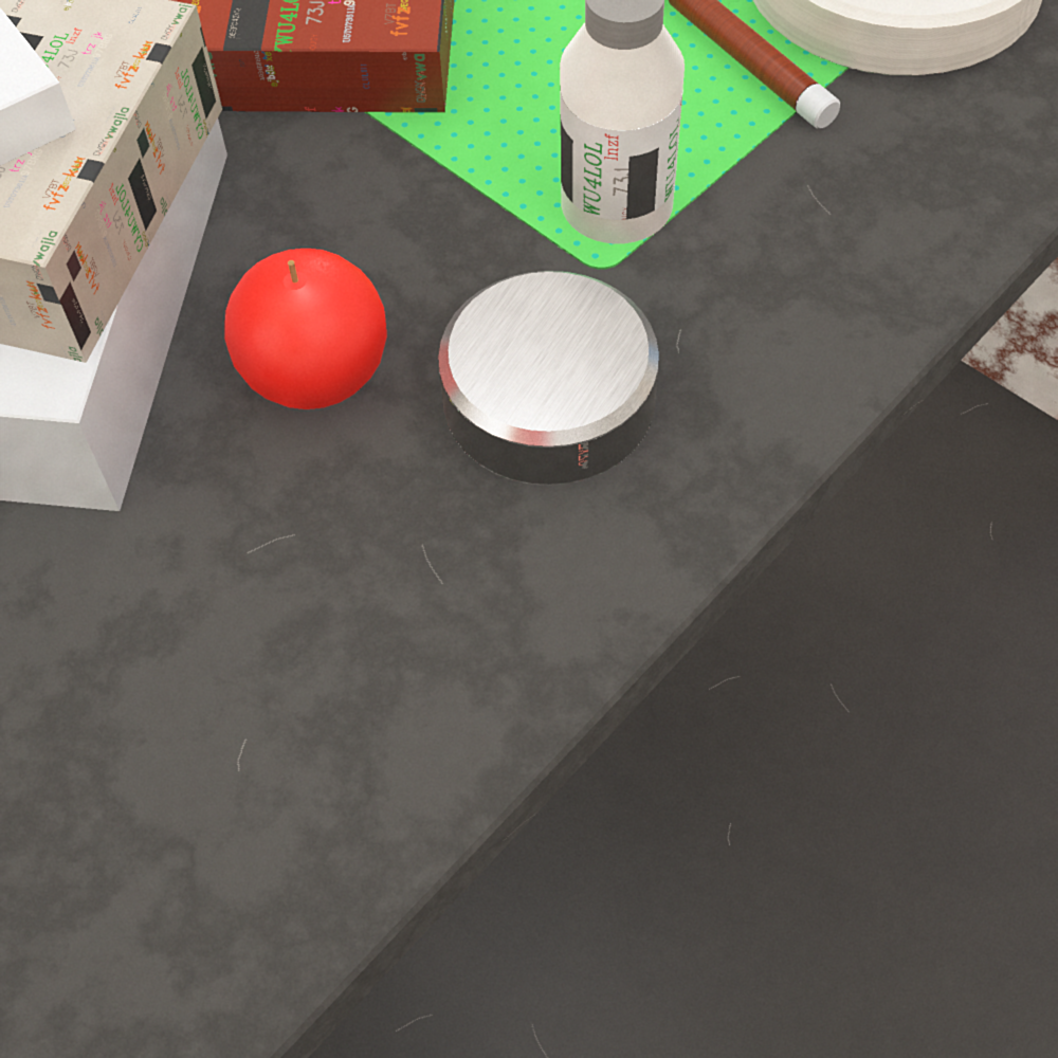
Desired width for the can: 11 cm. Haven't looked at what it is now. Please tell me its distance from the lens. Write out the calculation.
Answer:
Physical size ≈ 8.2 cm
Endpoints: (440, 378), (656, 378)
Apparent size = 656 - 440 = 216 px
Focal length ≈ 1560 px
Depth = focal length · physical size / apparent size = 1560 · 8.2 / 216 = 59.2 cm
